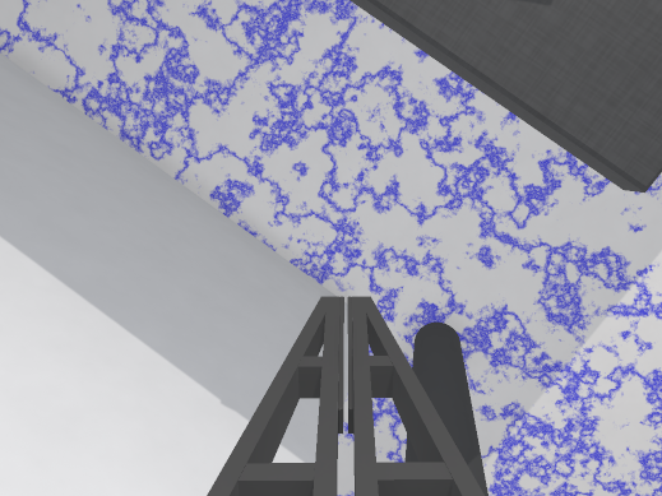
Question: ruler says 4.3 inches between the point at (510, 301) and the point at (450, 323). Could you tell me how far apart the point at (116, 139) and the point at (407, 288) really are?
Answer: 23.1 inches

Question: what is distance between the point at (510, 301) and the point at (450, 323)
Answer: 4.3 inches

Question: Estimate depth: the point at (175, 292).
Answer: 24.7 inches

